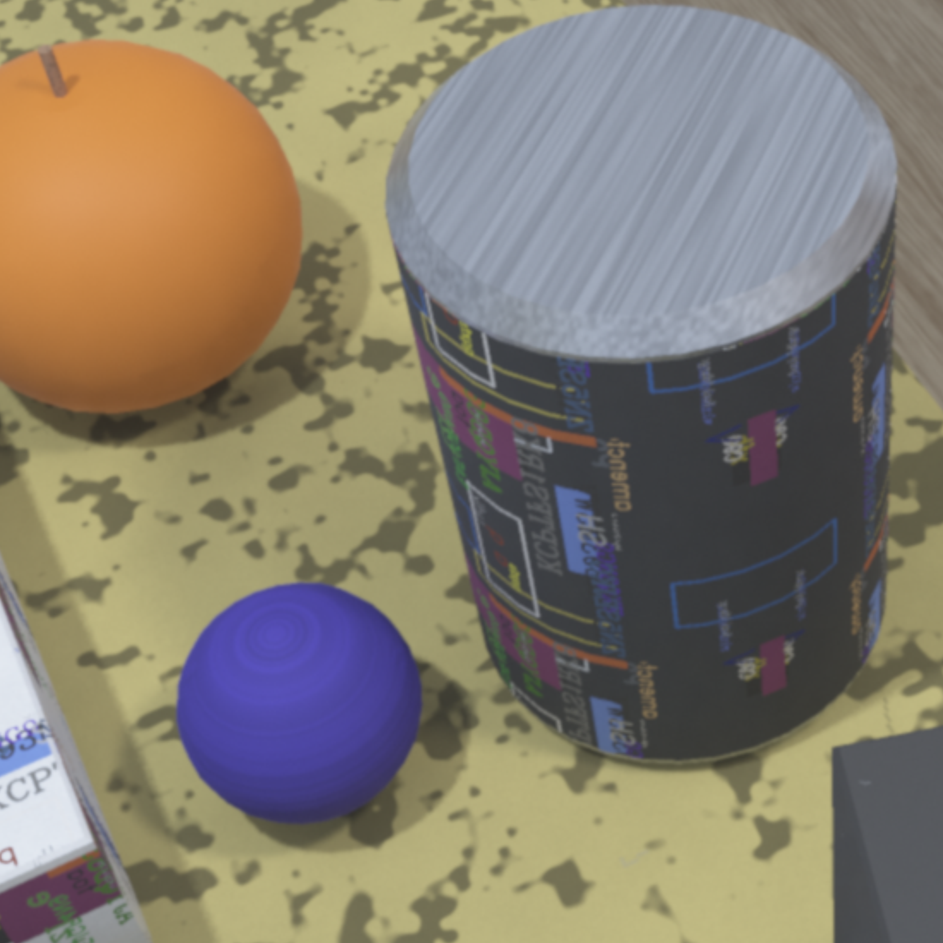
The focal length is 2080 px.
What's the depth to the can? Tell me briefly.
Maybe 280 mm.
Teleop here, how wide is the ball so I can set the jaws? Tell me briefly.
Roughly 38 mm.
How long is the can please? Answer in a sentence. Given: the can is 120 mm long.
It's 120 mm, as stated.
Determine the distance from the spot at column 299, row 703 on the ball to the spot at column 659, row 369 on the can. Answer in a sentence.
I get 87 mm.
